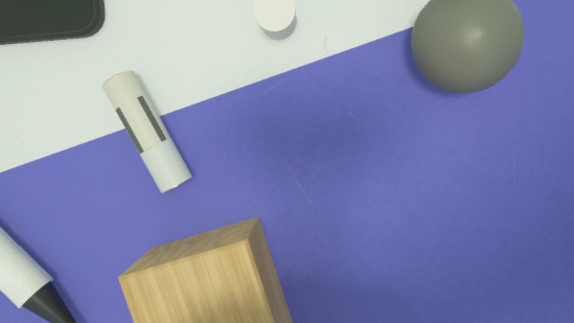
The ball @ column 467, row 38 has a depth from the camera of 16.9 centimetres.
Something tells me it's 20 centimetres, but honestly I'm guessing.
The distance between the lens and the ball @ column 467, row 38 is 16.9 centimetres.
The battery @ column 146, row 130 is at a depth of 20.2 centimetres.
